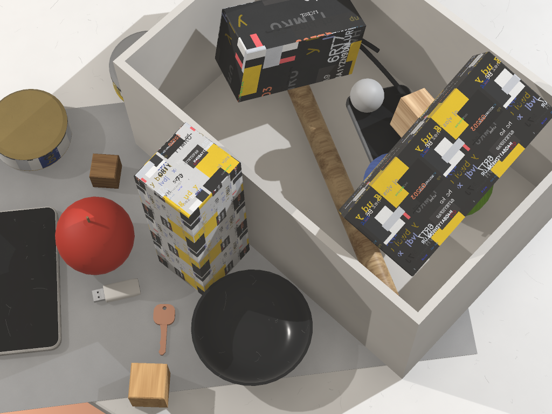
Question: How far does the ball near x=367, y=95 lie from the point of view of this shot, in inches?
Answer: 44.4

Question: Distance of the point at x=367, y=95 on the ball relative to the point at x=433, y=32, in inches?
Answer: 3.6

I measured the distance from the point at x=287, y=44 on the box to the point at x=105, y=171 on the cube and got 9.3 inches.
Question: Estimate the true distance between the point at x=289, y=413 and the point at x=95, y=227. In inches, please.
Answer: 10.2

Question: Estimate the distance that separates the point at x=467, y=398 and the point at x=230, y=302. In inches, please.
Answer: 9.9

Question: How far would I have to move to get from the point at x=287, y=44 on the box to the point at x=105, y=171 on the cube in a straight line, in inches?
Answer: 9.3

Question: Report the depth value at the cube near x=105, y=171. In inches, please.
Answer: 46.9

